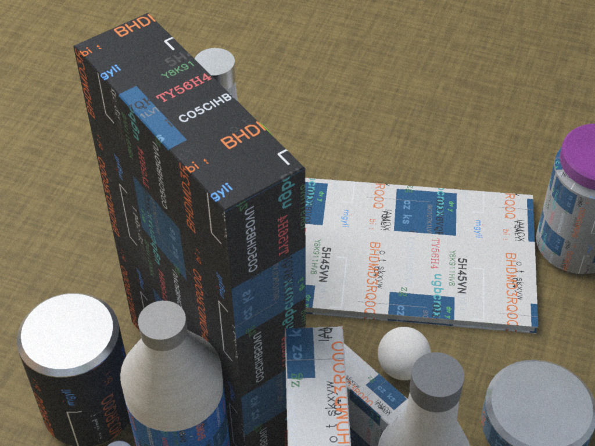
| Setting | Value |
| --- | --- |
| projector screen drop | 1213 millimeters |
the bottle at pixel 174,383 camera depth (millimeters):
702
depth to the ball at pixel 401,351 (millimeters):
860
